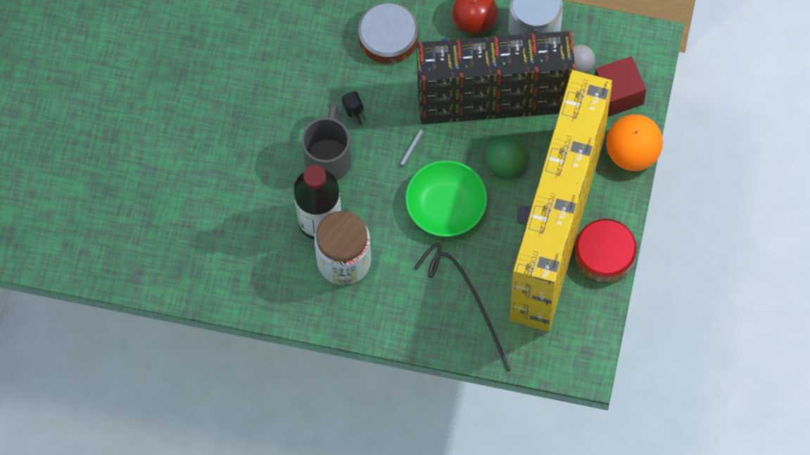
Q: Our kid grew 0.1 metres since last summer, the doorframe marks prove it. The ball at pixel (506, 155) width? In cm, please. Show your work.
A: Distance ≈ 391.5 cm
Edge pixels: (486, 156), (526, 156)
Span in the image = 526 − 486 = 40 px
Focal length ≈ 2810 px
True span = distance × span in the image / focal length = 391.5 × 40 / 2810 = 5.6 cm
